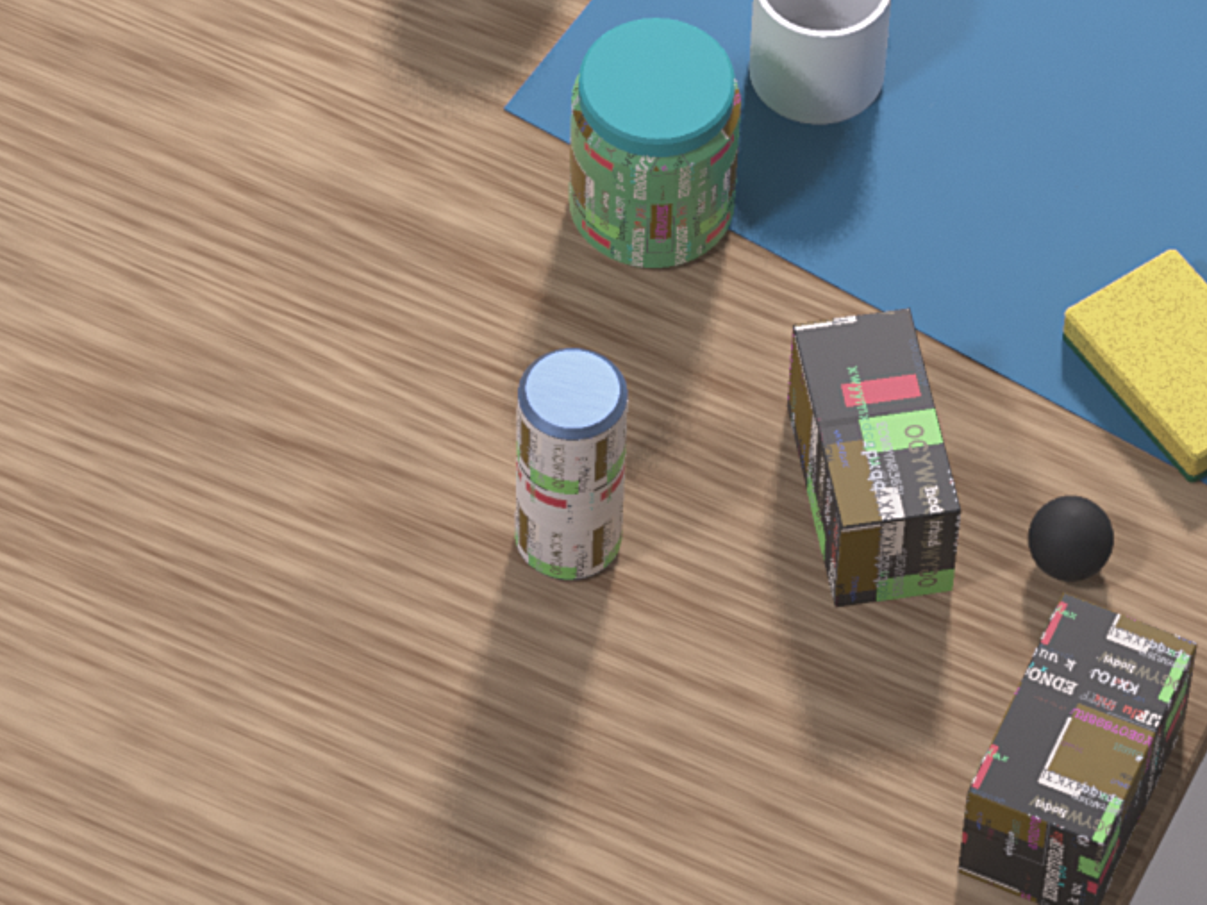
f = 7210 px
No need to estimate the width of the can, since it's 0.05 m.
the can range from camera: 3.35 m
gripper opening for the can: 0.05 m
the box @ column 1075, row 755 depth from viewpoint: 3.3 m
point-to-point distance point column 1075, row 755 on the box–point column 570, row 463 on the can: 0.27 m
